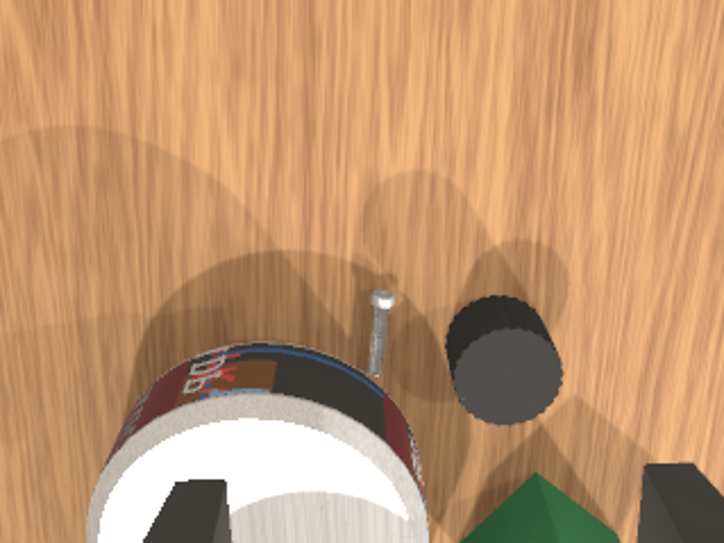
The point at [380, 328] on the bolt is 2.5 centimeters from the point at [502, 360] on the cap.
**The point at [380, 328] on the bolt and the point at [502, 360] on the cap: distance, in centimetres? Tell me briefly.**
I get 2.5 centimeters.

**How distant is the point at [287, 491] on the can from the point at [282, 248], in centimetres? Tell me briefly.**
Straight line: 4.5 centimeters.

